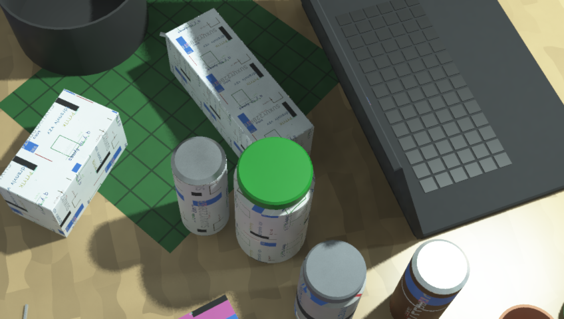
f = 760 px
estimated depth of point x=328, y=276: 68.5 cm
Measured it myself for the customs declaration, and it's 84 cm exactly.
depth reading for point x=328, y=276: 84 cm
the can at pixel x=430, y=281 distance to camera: 83.4 cm
